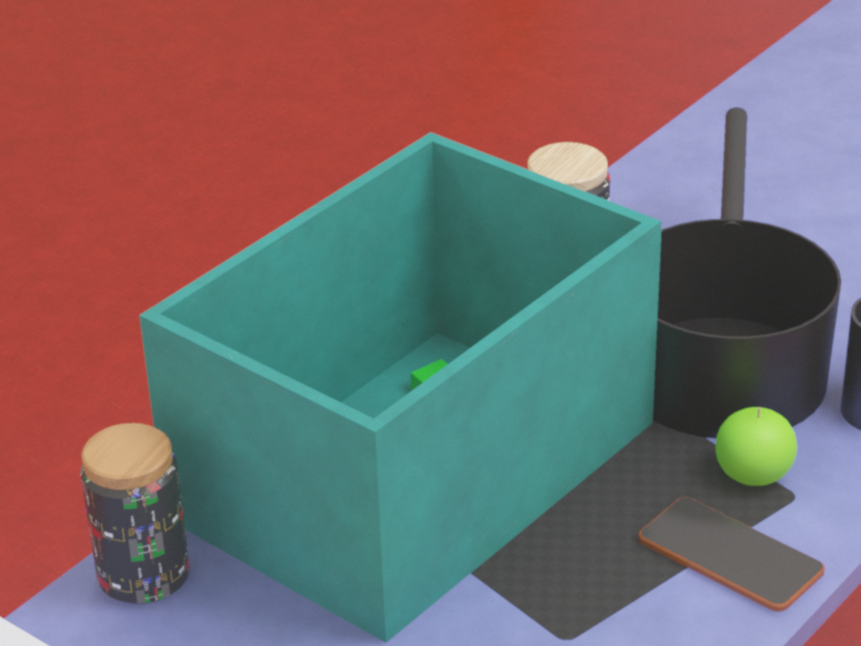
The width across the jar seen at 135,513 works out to 0.08 metres.
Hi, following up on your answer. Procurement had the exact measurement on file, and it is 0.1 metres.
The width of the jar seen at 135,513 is 0.1 metres.
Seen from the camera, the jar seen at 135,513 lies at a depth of 2.23 metres.
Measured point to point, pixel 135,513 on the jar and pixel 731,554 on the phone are 0.64 metres apart.
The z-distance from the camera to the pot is 2.66 metres.
